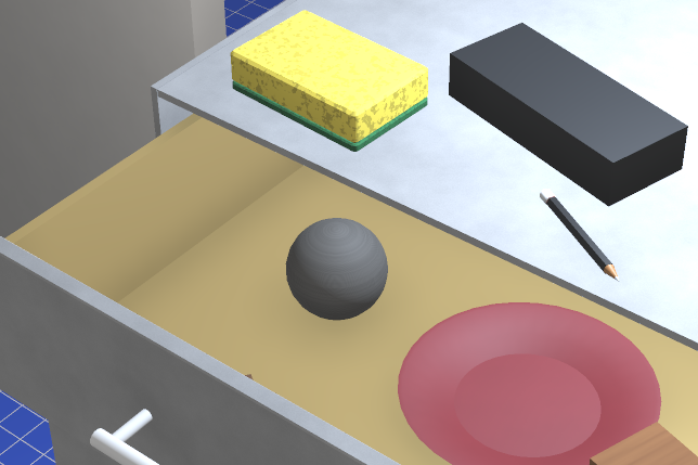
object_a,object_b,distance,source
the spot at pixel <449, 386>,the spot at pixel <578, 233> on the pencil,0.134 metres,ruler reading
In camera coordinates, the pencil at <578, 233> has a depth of 0.84 metres.
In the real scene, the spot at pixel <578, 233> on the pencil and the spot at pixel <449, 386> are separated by 0.134 metres, point to point.
